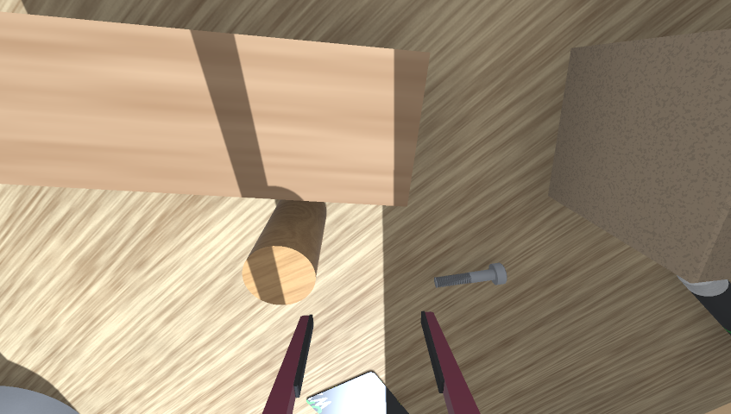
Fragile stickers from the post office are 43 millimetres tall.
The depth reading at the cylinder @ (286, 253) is 97 millimetres.
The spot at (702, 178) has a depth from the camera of 81 millimetres.
